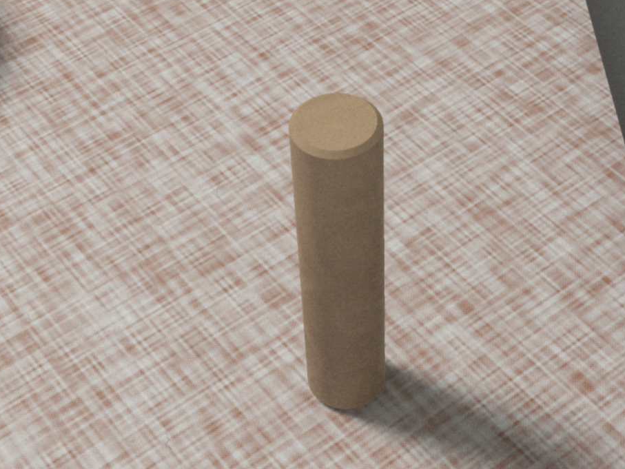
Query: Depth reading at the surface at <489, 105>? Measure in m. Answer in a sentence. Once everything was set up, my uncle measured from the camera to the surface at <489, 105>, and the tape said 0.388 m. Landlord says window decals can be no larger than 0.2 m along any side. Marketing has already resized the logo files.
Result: Along the camera's viewing axis, the surface at <489, 105> is 0.388 m out.
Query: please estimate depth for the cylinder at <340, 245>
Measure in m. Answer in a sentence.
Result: The camera is separated from the cylinder at <340, 245> by 0.278 m.
